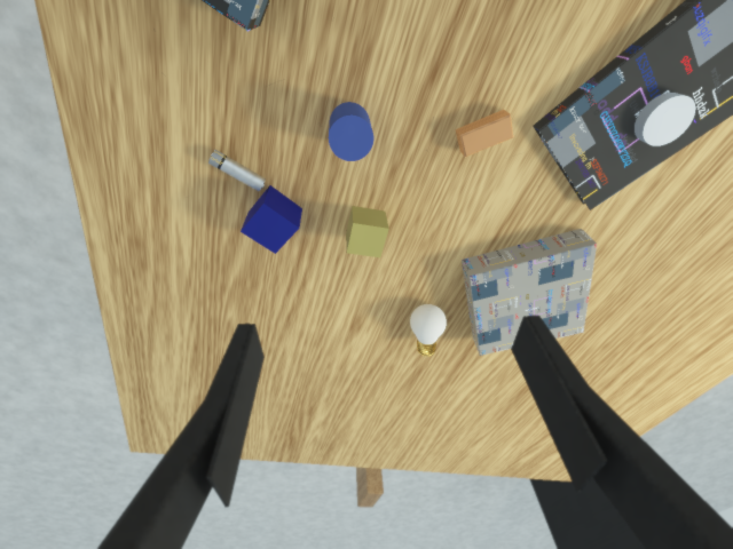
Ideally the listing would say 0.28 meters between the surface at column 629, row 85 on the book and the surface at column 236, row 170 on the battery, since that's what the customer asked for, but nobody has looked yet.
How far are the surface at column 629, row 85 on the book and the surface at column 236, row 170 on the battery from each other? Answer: That's roughly 0.35 meters.
